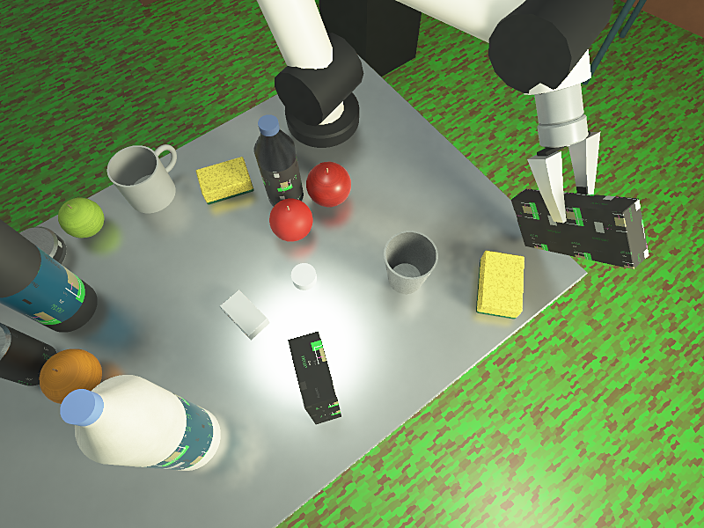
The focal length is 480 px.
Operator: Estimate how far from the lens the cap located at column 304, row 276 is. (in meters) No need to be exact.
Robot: 0.78
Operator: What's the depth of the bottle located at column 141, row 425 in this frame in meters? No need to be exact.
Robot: 0.47
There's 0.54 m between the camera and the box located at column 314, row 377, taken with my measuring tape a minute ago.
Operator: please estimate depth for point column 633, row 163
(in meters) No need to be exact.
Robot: 1.89
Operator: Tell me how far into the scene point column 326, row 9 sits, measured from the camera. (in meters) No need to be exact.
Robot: 1.97
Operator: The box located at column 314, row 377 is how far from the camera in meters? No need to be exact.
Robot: 0.54
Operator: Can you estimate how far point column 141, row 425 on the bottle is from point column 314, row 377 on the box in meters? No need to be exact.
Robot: 0.18
